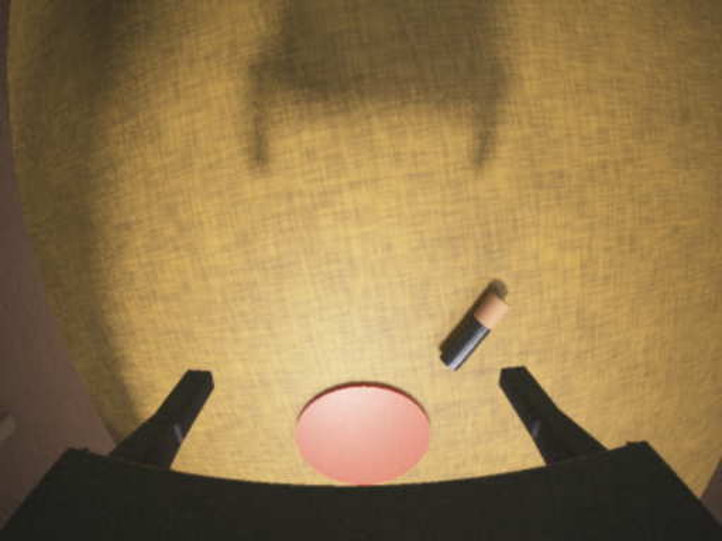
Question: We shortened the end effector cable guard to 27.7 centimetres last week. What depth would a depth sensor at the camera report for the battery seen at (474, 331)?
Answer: 20 centimetres.

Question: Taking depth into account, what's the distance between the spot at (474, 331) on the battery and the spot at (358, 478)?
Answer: 14.3 centimetres.

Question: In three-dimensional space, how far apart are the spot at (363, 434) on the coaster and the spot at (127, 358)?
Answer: 17.4 centimetres.

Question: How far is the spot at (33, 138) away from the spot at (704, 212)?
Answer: 49.9 centimetres.

